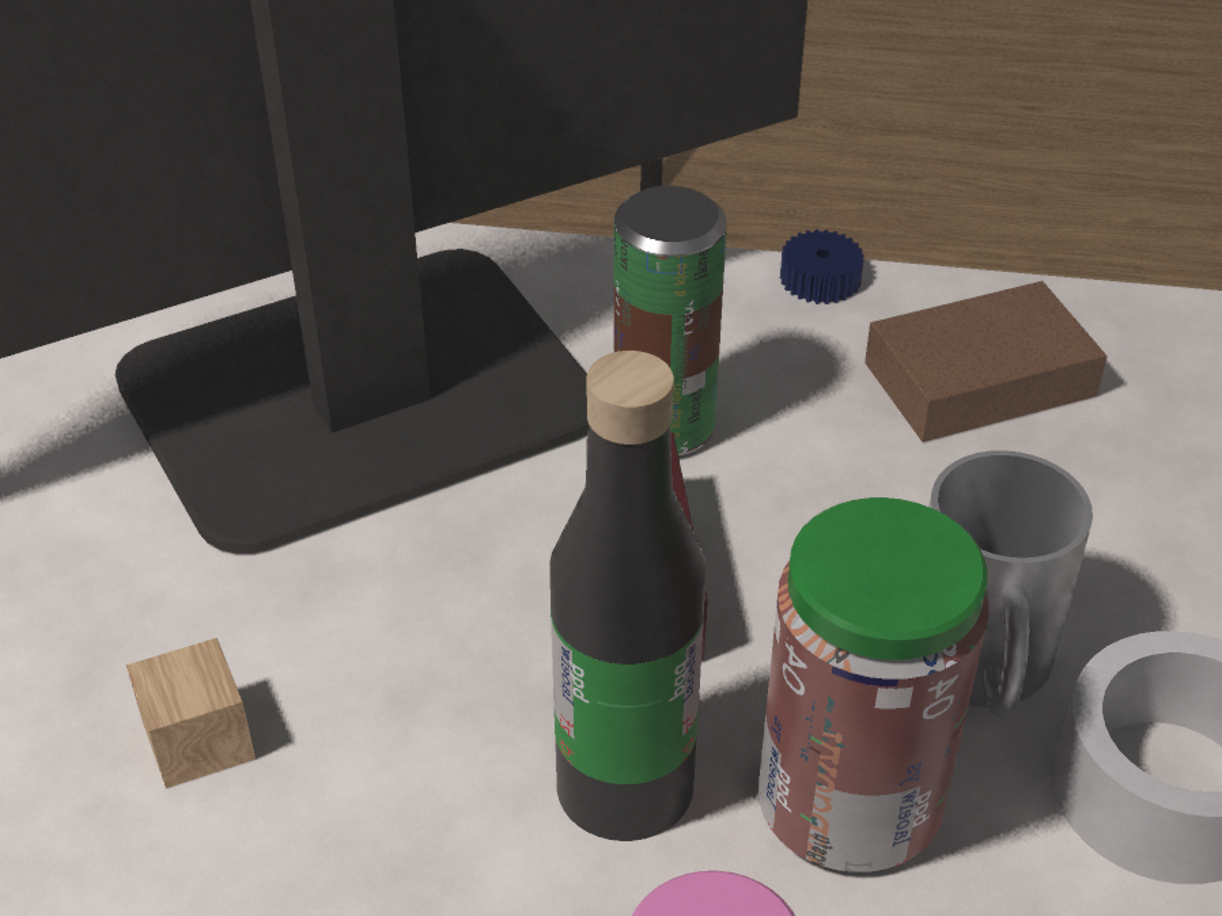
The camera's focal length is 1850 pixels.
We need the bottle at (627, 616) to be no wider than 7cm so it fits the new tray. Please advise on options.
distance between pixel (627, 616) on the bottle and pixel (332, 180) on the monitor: 29cm
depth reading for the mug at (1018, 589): 78cm
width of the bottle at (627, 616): 6cm
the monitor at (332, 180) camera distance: 84cm
